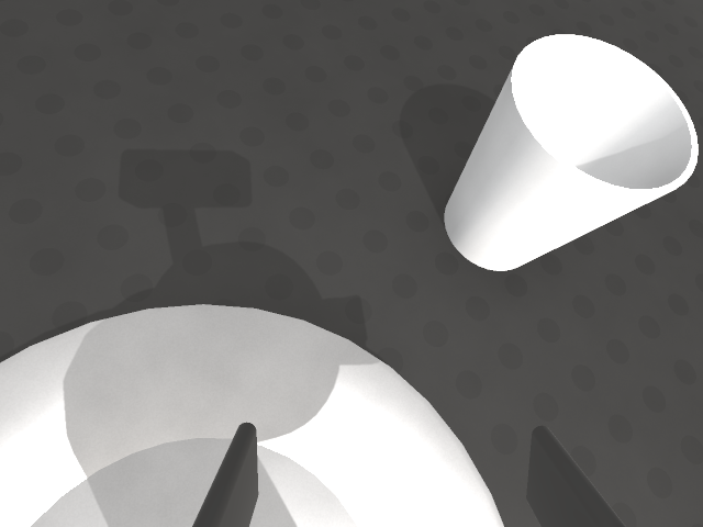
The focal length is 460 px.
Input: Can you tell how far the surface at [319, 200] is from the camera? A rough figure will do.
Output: 26 centimetres
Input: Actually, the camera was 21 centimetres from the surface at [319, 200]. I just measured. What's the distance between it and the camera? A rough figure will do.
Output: 21 centimetres
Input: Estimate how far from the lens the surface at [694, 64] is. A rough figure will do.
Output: 32 centimetres
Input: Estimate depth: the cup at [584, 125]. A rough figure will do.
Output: 19 centimetres
